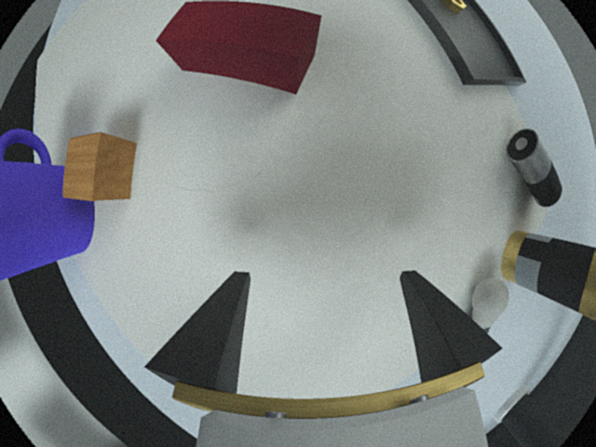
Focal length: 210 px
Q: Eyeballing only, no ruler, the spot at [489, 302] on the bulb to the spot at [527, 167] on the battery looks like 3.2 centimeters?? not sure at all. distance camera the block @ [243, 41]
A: 6.1 centimeters
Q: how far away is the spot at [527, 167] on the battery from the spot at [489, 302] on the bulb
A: 9.7 centimeters
